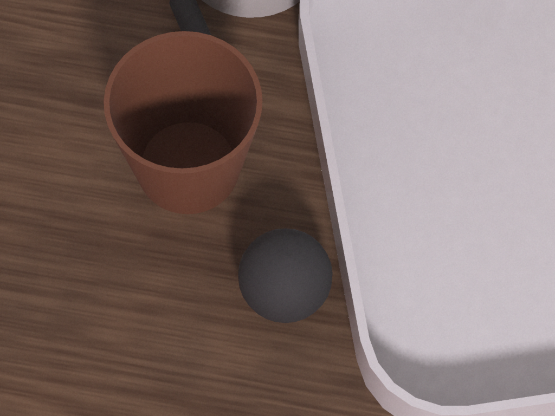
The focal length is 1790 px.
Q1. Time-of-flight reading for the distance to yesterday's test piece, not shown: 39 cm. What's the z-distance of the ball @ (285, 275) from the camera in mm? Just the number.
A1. 964

